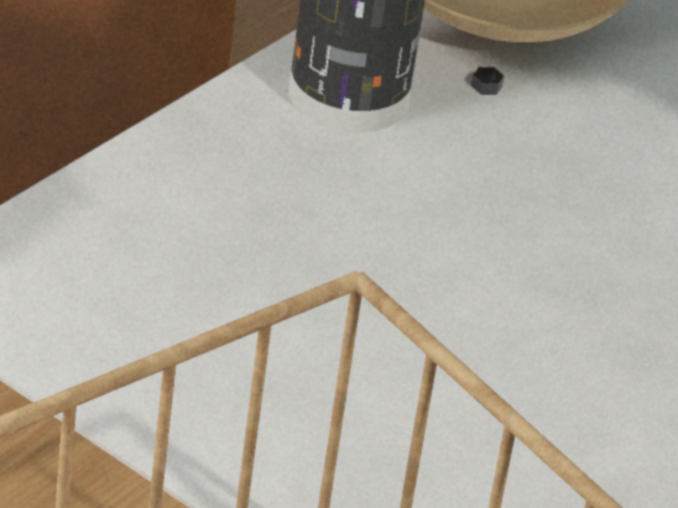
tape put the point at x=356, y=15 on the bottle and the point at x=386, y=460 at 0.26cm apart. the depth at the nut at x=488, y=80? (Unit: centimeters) That's 178cm.
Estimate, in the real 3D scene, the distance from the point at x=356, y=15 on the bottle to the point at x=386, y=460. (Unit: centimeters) 0.26cm can't be right. It looks like about 28cm.
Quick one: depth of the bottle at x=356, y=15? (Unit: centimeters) I'd say 169cm.
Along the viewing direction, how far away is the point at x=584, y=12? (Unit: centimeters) The camera is 184cm from the point at x=584, y=12.
